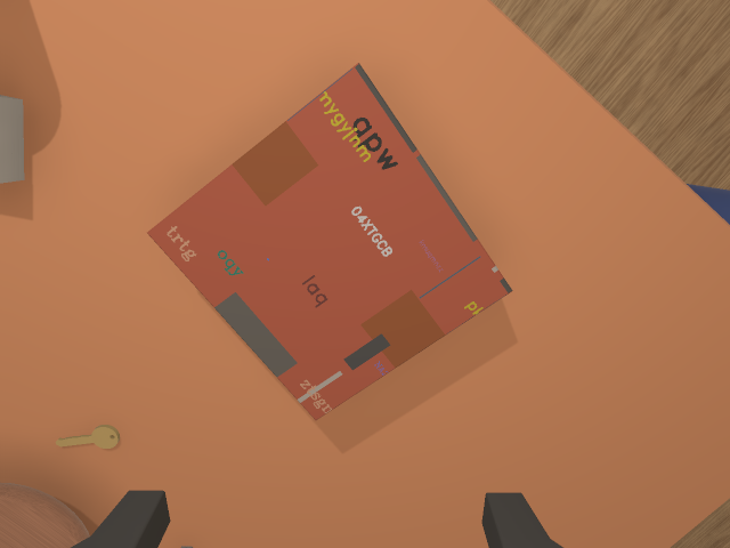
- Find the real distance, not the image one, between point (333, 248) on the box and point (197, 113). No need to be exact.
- 13 centimeters
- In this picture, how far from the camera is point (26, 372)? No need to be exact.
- 36 centimeters
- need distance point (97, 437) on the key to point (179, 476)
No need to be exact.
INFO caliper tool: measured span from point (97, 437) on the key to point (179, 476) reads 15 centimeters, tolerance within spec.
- 15 centimeters
